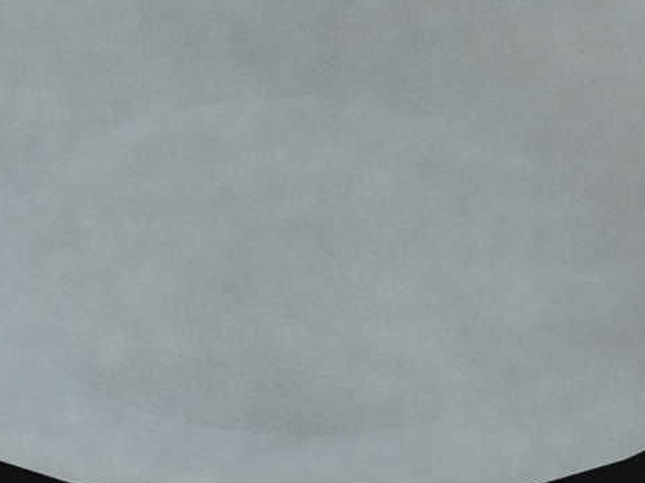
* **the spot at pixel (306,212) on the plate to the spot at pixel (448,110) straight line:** 4 centimeters
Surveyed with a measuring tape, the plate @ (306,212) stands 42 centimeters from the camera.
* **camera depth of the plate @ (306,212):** 42 centimeters
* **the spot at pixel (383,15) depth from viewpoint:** 46 centimeters
